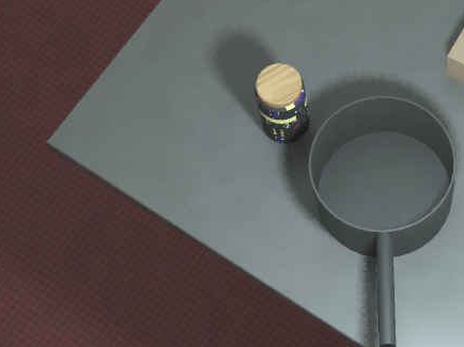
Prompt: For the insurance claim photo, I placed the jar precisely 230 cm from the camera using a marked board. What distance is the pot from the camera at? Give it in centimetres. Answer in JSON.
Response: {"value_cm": 240}

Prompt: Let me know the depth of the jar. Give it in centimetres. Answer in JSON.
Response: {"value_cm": 230}

